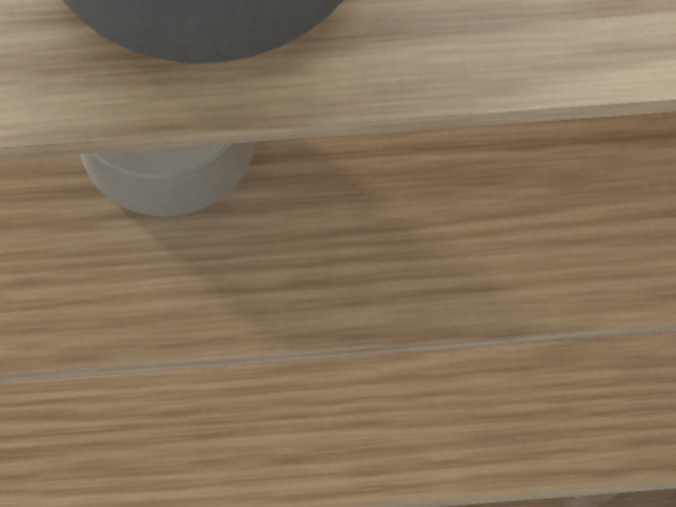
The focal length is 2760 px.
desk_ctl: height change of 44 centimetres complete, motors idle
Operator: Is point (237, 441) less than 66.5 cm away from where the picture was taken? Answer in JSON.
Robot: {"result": false}
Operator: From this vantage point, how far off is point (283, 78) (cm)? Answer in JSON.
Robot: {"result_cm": 59}
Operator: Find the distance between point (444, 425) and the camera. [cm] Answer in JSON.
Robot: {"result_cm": 83.9}
